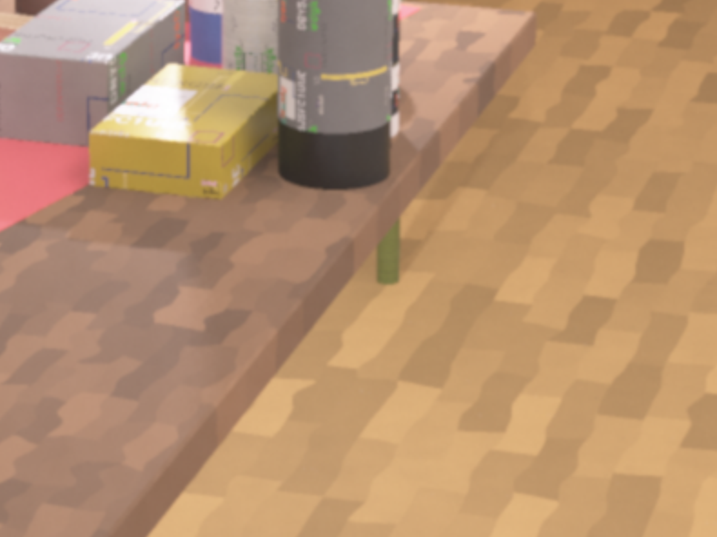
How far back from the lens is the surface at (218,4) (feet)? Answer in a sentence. Seen from the camera, the surface at (218,4) lies at a depth of 7 ft.
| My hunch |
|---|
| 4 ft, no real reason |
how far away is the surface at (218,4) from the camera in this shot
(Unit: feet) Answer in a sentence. The distance between the lens and the surface at (218,4) is 7 ft.
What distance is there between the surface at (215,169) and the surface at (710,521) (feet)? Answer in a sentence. From the surface at (215,169) to the surface at (710,521) it is 4 ft.
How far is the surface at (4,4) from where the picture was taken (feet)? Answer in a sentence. The range from the camera to the surface at (4,4) is 8 ft.
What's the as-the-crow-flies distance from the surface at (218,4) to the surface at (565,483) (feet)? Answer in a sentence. The straight-line distance between the surface at (218,4) and the surface at (565,483) is 3 ft.
